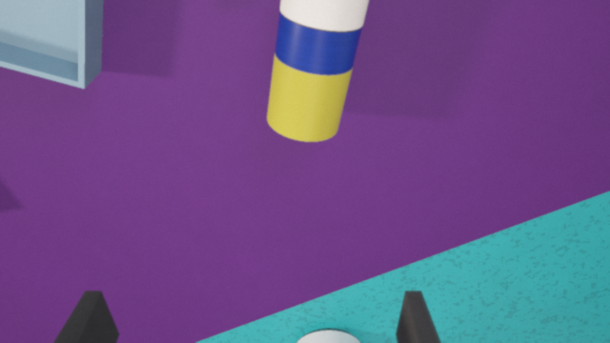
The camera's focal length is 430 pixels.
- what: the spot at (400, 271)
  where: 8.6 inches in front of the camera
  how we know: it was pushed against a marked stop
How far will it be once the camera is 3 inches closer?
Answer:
That comes to 5.6 inches.
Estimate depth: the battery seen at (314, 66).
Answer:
It's 4.9 inches away.
